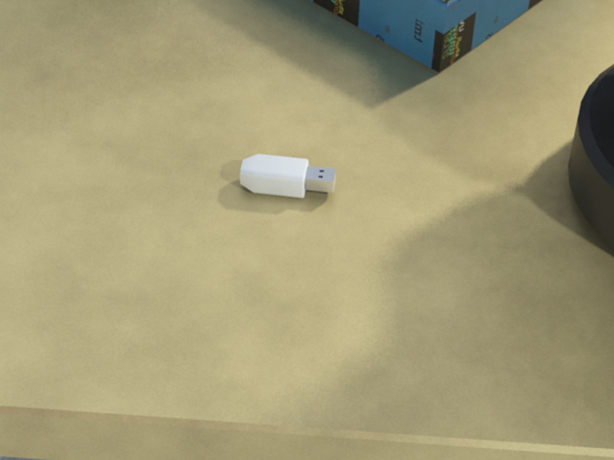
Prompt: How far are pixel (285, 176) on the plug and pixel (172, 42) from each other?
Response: The vector from pixel (285, 176) on the plug to pixel (172, 42) has a length of 4.7 in.

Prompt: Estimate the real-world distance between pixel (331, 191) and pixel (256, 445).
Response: The 3D distance between pixel (331, 191) and pixel (256, 445) comes to 4.9 in.

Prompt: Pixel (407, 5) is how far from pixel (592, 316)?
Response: A string stretched from pixel (592, 316) to pixel (407, 5) would measure 7 in.

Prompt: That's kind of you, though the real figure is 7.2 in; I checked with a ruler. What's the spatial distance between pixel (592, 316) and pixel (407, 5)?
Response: In the real scene, pixel (592, 316) and pixel (407, 5) are separated by 7.2 in, point to point.

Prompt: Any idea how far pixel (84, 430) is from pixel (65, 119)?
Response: A string stretched from pixel (84, 430) to pixel (65, 119) would measure 6.7 in.

